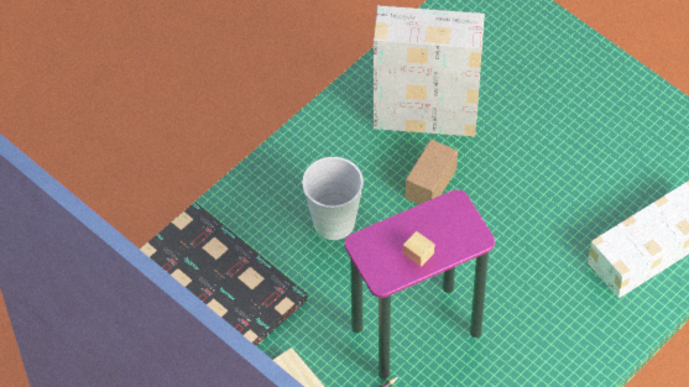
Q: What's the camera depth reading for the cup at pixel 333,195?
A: It's roughly 3.17m from the lens.
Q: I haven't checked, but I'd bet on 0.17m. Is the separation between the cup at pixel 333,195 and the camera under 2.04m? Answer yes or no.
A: no
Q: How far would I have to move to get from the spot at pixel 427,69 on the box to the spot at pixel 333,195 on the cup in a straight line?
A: Approximately 0.24m.
